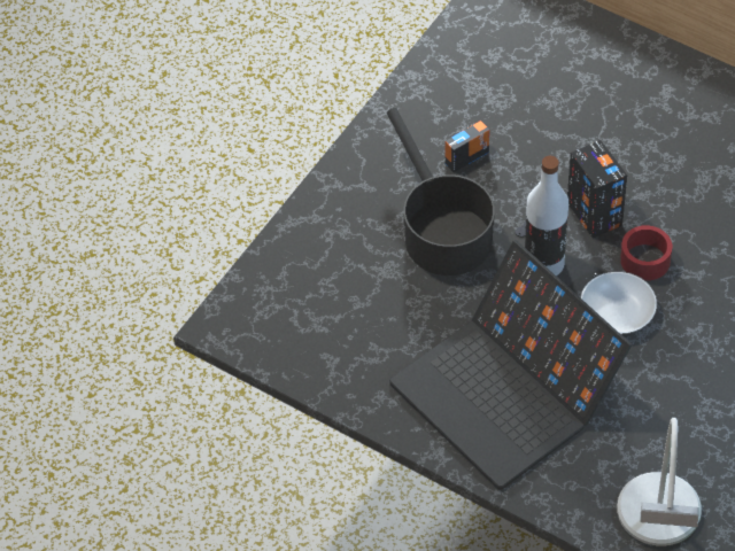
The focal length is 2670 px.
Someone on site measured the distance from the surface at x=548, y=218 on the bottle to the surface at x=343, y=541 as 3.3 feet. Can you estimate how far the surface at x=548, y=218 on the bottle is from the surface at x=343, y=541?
3.3 feet
